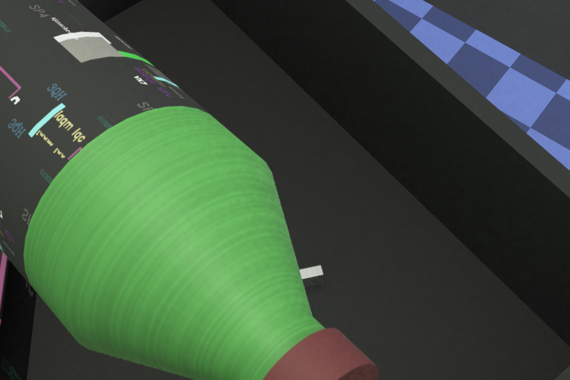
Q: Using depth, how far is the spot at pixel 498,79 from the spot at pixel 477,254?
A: 3.6 in.
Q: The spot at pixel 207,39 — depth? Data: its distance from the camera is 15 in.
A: 15 in.
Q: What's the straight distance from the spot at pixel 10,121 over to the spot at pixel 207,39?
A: 6.6 in.
